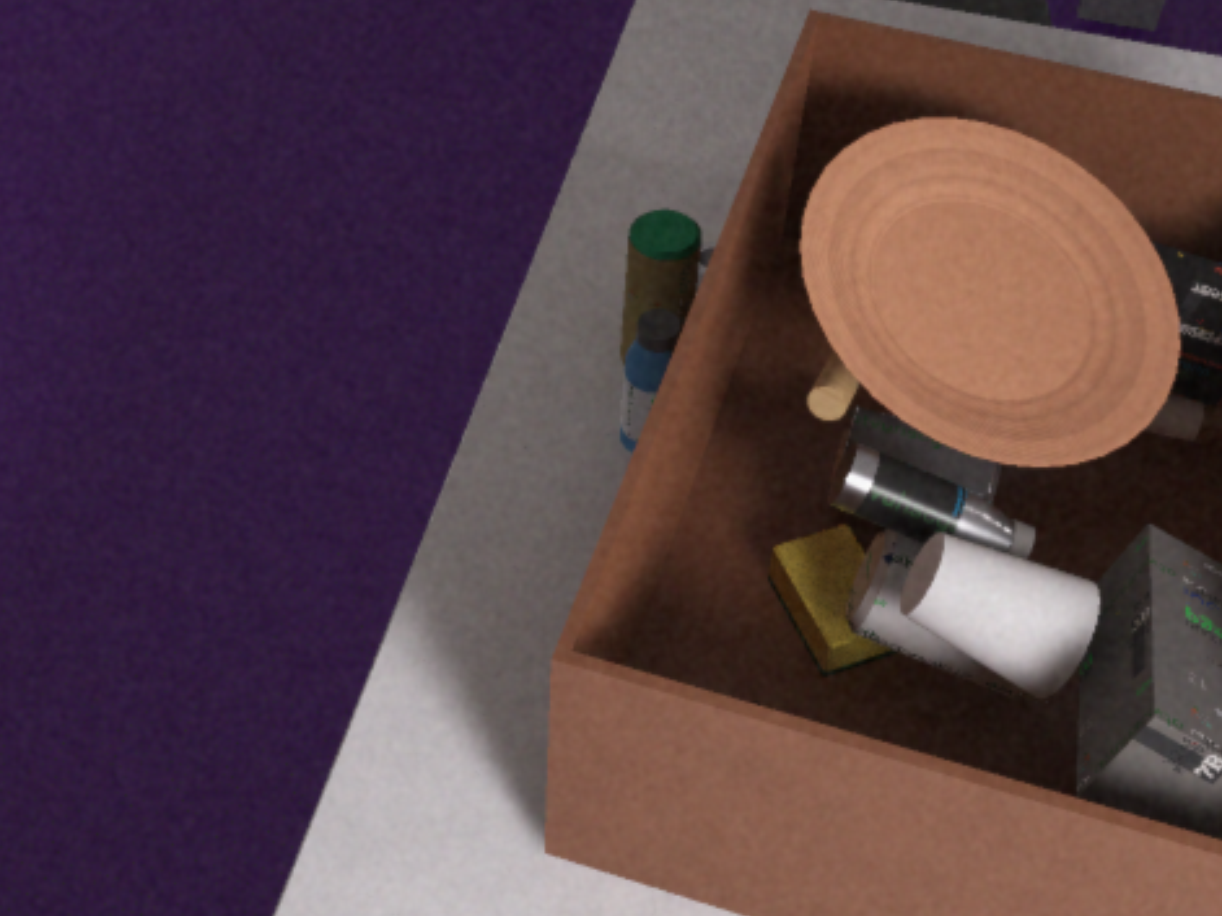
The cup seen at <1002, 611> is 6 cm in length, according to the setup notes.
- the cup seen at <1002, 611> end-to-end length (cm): 6
